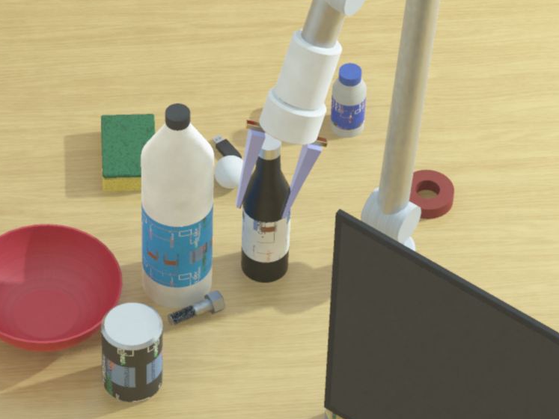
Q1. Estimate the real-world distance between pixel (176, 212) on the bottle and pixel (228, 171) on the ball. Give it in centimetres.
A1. 25 centimetres

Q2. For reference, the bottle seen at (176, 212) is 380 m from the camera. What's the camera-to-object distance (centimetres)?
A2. 380 m can't be right. It looks like about 384 centimetres.

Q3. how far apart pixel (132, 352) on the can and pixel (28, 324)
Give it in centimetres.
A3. 21 centimetres

